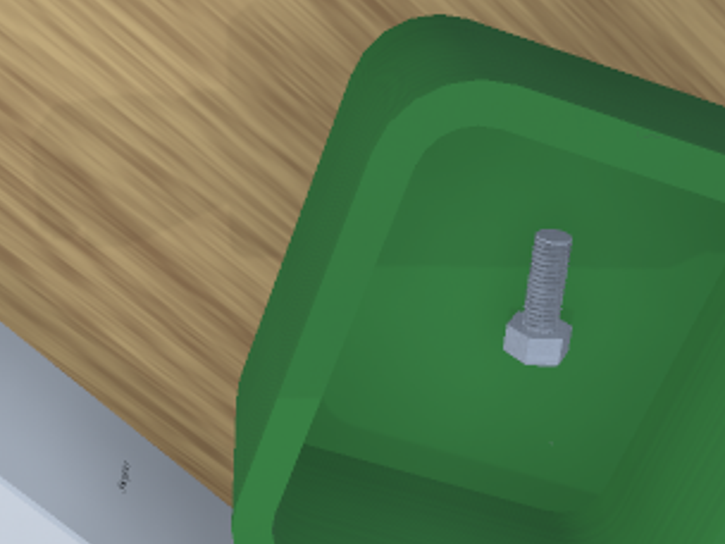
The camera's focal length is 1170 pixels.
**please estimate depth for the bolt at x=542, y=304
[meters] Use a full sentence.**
The camera sees the bolt at x=542, y=304 at a depth of 0.251 m.

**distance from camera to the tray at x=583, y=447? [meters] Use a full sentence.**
Measured from the camera, the tray at x=583, y=447 is 0.278 m away.

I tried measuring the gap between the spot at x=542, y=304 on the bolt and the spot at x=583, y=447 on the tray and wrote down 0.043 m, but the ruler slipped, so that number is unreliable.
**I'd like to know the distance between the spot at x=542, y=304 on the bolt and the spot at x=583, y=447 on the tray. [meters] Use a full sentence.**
A string stretched from the spot at x=542, y=304 on the bolt to the spot at x=583, y=447 on the tray would measure 0.046 m.

